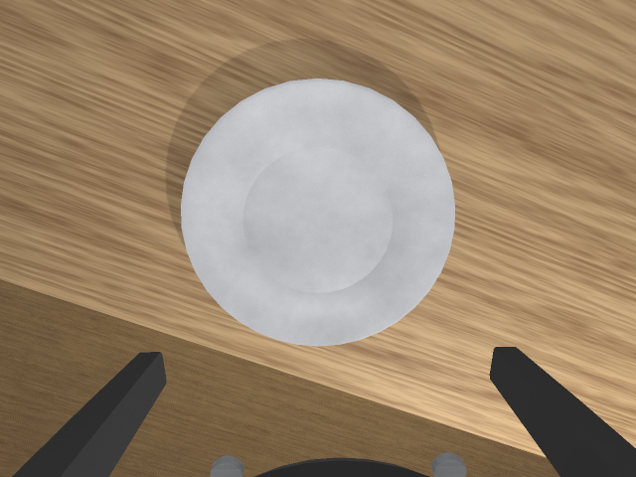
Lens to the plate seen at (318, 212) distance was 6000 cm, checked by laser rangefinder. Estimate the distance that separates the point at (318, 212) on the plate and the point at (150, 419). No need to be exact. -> 165 cm
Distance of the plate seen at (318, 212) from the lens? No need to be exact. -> Roughly 27 cm. The 6000 cm figure must have the wrong number or unit.
